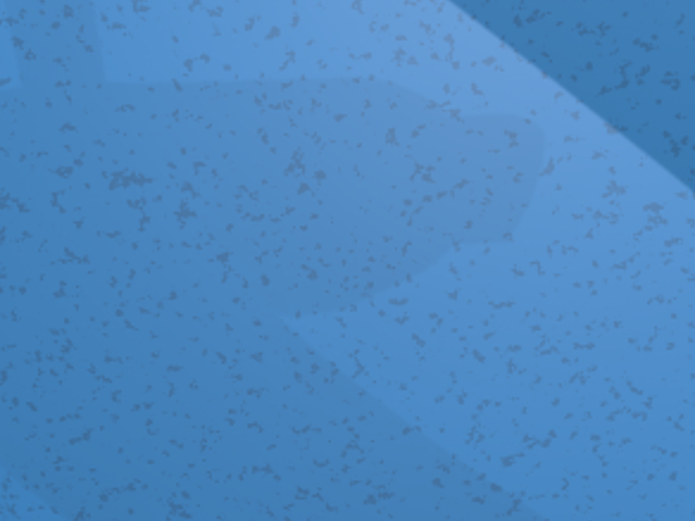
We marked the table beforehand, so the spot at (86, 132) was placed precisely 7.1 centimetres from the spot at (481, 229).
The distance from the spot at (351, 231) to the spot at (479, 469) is 6.1 centimetres.
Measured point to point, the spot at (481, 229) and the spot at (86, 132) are 7.1 centimetres apart.
